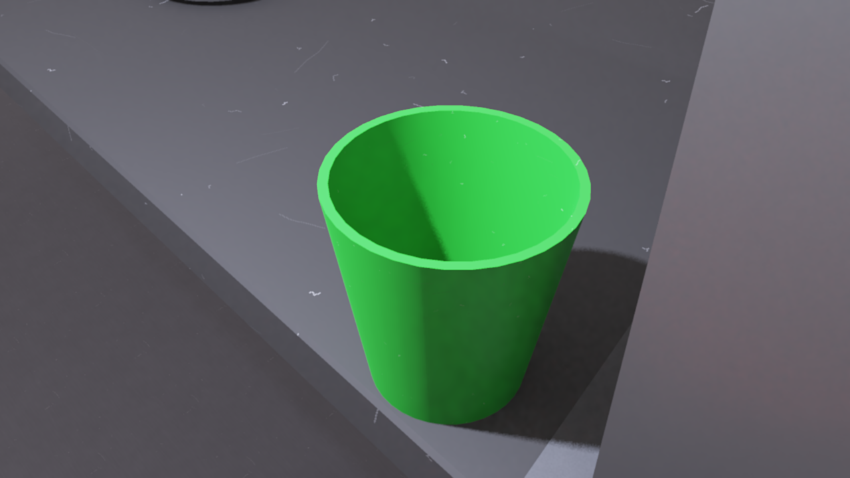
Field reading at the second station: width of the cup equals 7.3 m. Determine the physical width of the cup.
I think there's been a mix-up: it looks like 7.3 centimetres, not 7.3 m.
